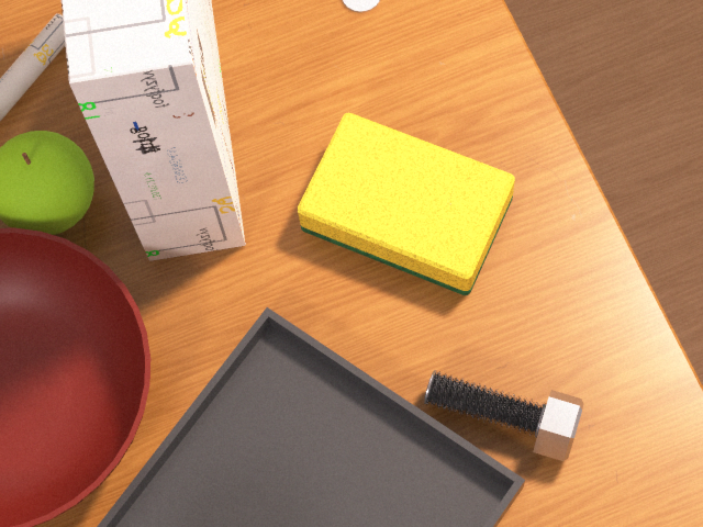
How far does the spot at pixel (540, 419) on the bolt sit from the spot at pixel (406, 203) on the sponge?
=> About 142 mm
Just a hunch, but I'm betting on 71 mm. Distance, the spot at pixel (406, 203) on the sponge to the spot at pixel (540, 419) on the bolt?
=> About 142 mm
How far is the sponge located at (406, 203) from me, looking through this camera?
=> About 865 mm
